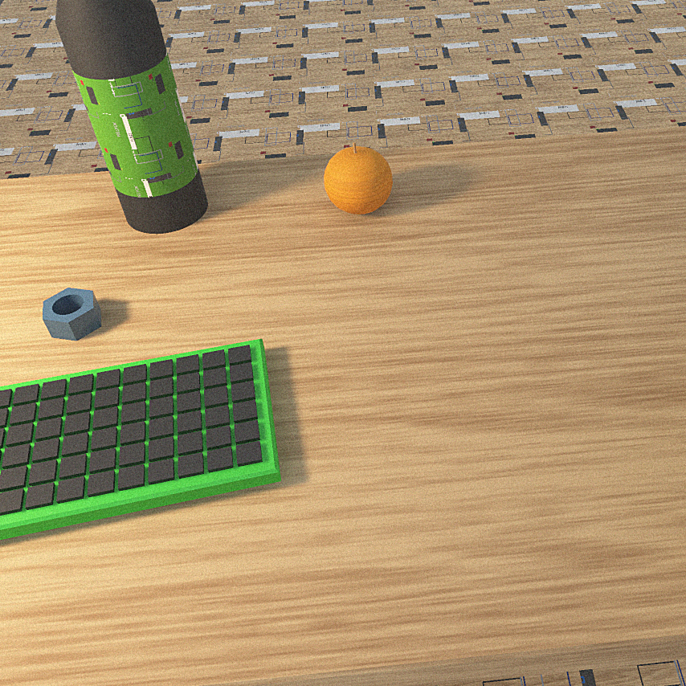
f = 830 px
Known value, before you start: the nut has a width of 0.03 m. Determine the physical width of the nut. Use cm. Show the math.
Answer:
Physical span = 3.0 cm (your figure)
So the width is 3.0 cm.
